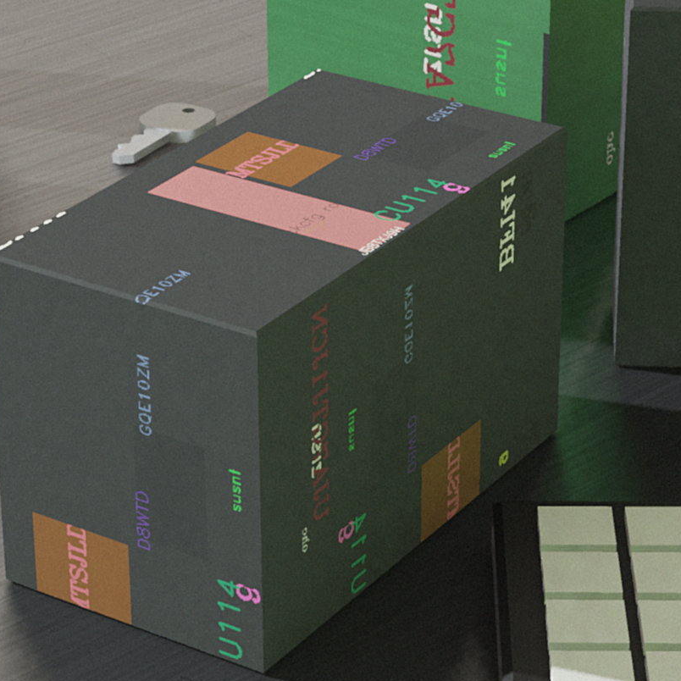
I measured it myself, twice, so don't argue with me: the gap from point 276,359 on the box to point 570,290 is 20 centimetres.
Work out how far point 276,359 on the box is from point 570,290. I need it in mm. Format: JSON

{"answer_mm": 200}

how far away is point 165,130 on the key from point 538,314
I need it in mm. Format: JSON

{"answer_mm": 212}

